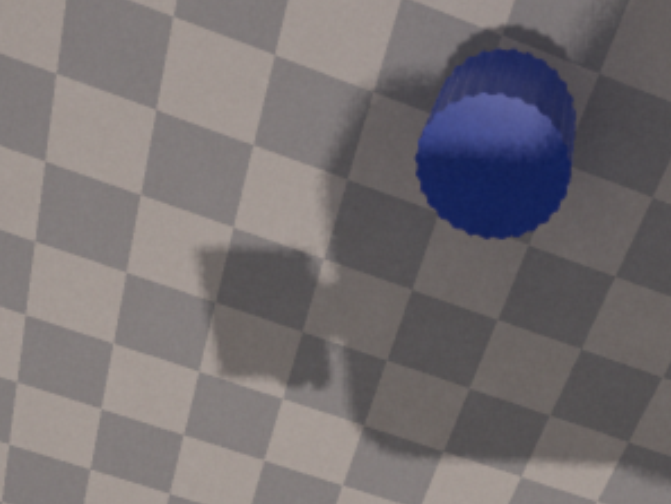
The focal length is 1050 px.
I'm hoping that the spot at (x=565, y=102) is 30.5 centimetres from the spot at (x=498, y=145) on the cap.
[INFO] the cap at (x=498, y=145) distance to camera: 12.7 centimetres.
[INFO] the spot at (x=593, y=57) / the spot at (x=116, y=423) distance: 10.1 centimetres.
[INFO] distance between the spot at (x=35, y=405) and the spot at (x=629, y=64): 11.3 centimetres.
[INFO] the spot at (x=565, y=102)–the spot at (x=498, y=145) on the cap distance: 1.5 centimetres.
